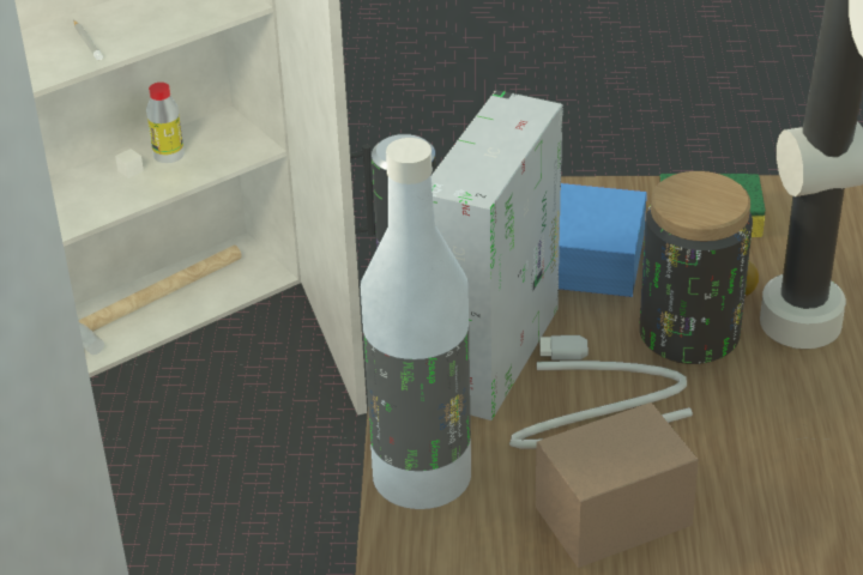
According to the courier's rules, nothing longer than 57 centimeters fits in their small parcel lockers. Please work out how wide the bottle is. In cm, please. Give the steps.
Depth ≈ 123.8 cm
Edge pixels: (364, 324), (468, 322)
Span in the image = √((468 − 364)² + (324 − 322)²) = 104 px
Focal length ≈ 1750 px
Actual span = depth × span in the image / focal length = 123.8 × 104 / 1750 = 7.4 cm
